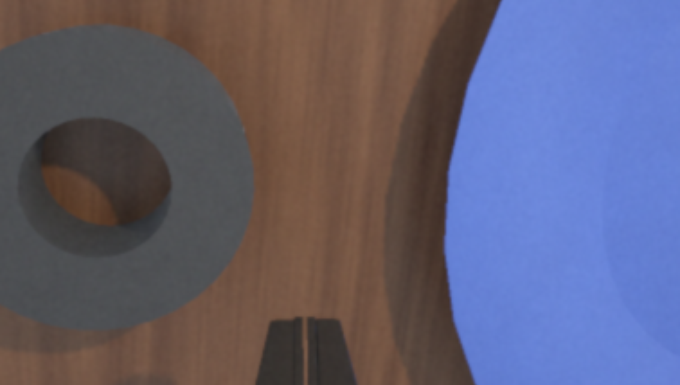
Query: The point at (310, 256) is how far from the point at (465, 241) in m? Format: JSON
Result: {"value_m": 0.041}
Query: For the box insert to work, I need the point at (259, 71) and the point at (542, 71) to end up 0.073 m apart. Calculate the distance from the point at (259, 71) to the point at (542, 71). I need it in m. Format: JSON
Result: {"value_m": 0.069}
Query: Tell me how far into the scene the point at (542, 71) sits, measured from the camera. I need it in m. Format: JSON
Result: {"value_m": 0.146}
